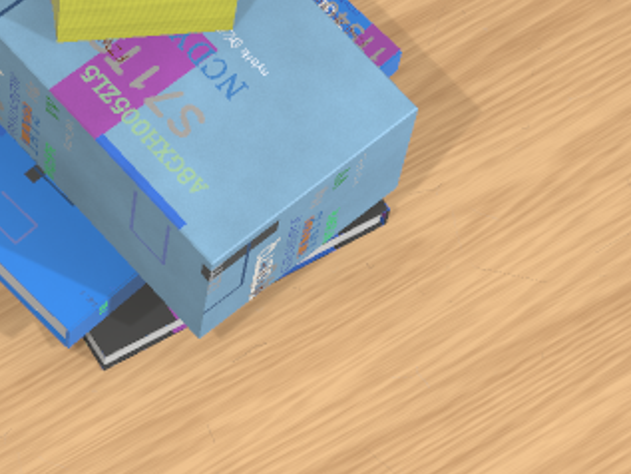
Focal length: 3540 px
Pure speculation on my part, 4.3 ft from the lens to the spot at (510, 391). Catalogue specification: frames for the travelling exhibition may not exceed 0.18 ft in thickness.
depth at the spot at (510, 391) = 5 ft.
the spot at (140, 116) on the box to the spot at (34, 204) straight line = 0.3 ft.
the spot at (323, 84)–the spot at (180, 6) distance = 0.2 ft.
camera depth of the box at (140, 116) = 4.7 ft.
